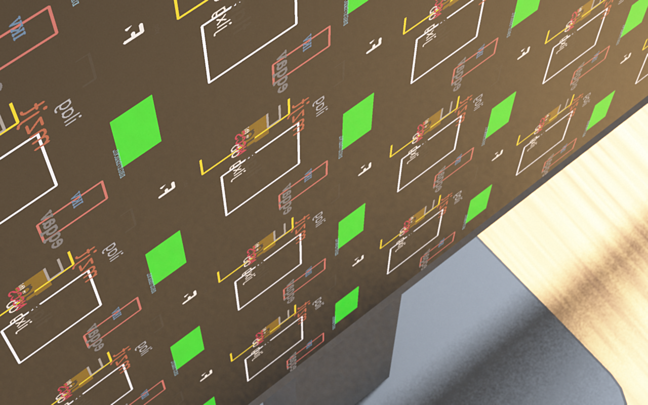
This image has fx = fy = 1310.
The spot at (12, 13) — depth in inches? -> ~8.4 inches
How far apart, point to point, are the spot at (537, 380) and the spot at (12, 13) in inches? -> ~17.4 inches
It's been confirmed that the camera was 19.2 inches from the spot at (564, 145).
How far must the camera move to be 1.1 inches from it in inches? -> 18.1 inches
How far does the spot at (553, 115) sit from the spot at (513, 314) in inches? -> ~7.7 inches
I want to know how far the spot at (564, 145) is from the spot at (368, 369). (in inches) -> ~5.8 inches
